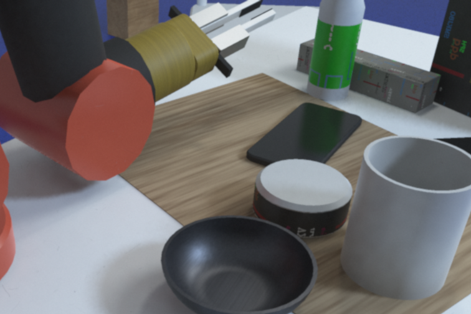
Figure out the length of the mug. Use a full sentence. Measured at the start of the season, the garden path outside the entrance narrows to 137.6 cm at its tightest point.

The true length of the mug, not its pixel size, is 12.8 cm.

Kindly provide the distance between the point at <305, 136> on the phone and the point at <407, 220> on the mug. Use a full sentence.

The point at <305, 136> on the phone and the point at <407, 220> on the mug are 25.6 cm apart.

